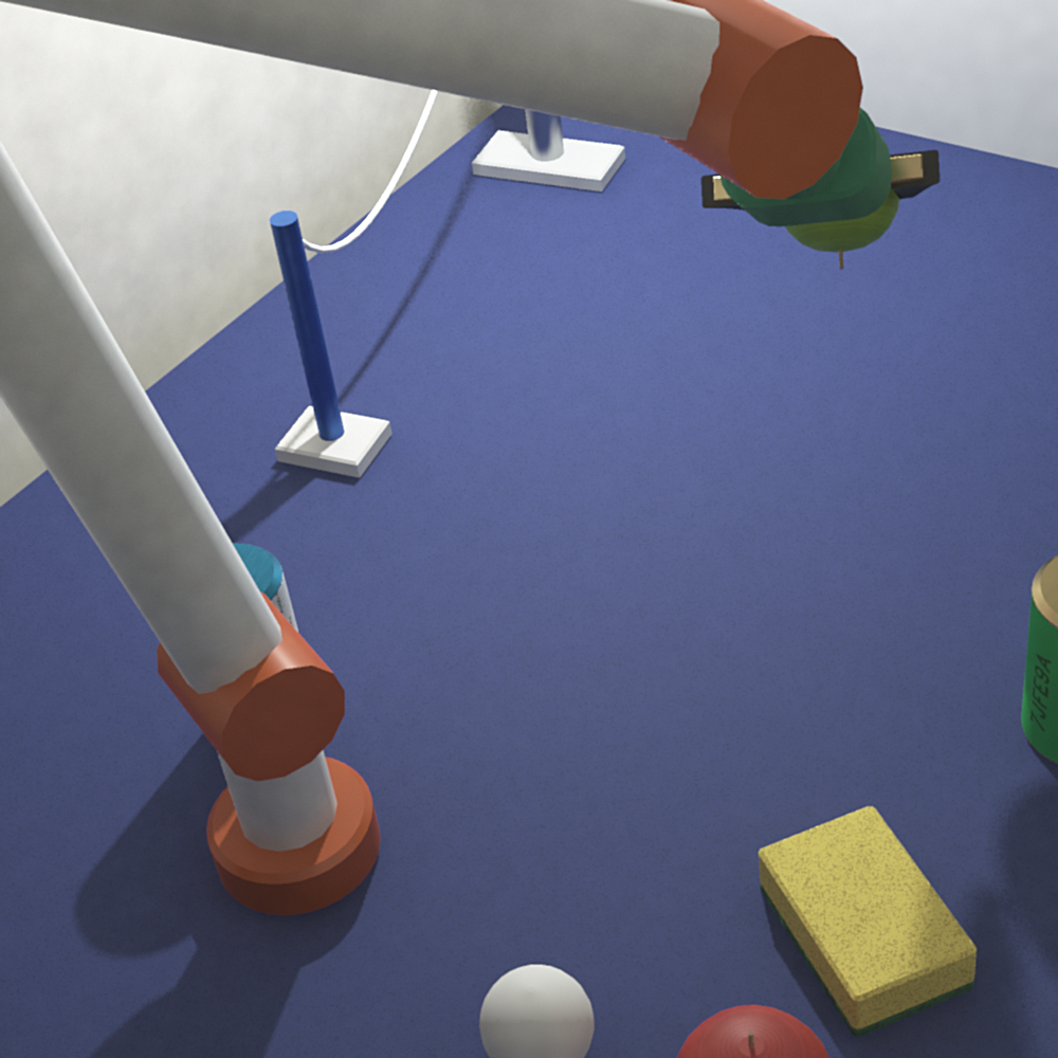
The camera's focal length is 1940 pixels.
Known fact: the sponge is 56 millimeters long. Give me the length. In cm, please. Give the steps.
Actual size ≈ 5.6 cm, as given
No estimate is needed, so the answer is 5.6 cm.
